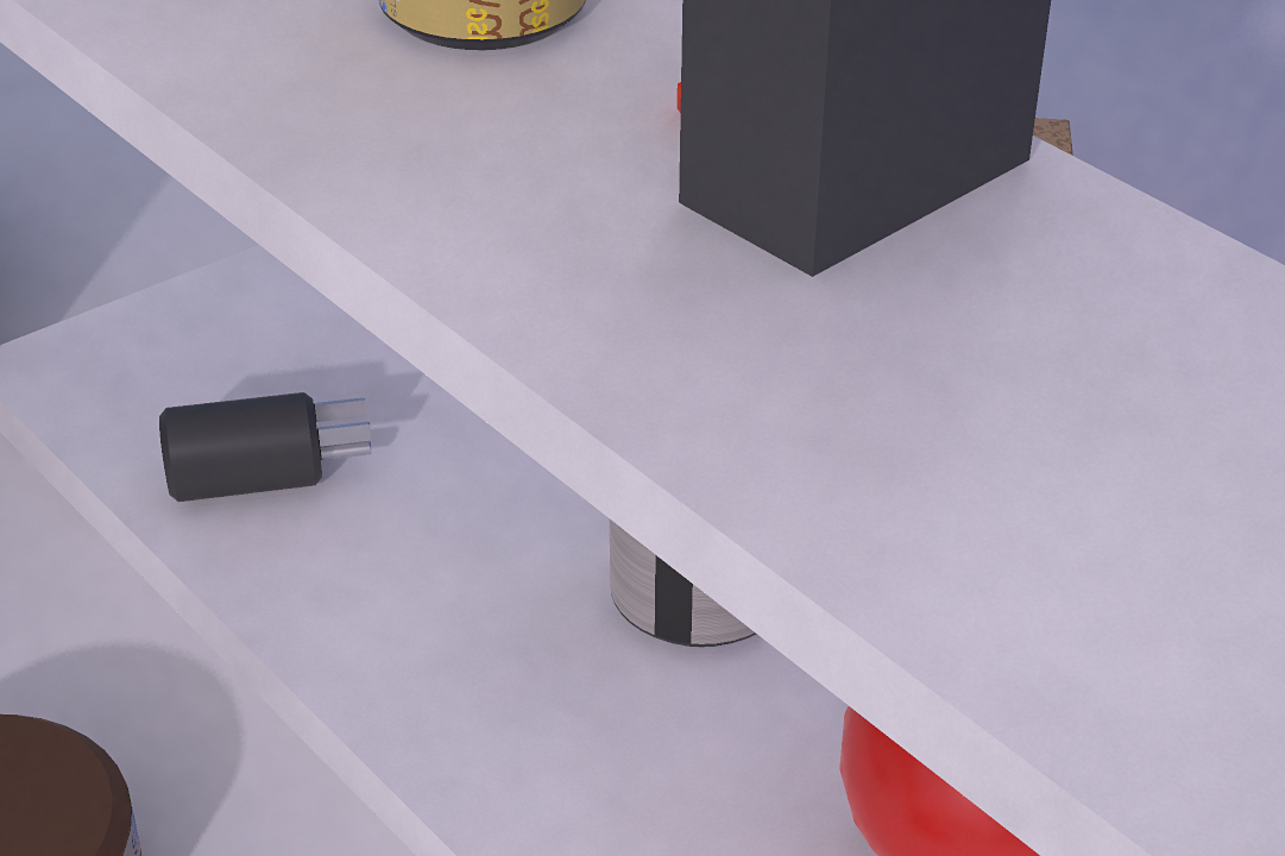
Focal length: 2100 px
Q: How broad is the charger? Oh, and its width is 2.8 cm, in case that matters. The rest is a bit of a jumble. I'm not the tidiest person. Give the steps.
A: True span ~ 2.8 cm (from the question)
There's nothing to calculate: the width is 2.8 cm.
